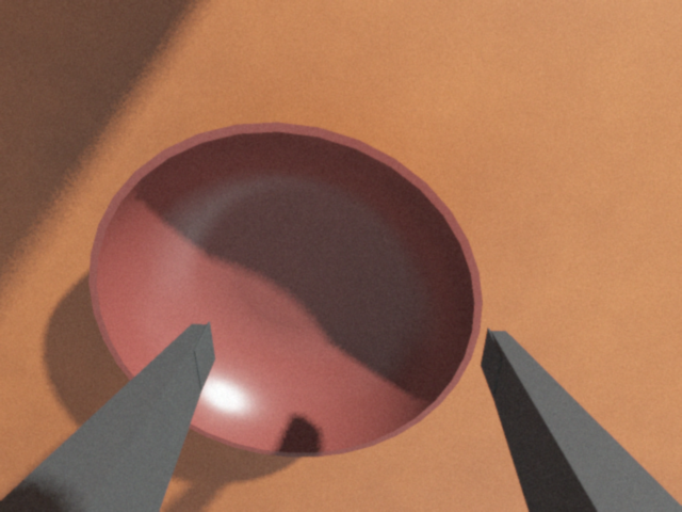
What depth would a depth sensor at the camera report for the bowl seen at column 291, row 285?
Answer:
21.2 cm.
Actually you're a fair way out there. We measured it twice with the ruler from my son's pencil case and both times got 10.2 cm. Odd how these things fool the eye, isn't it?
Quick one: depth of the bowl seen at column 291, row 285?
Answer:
10.2 cm.
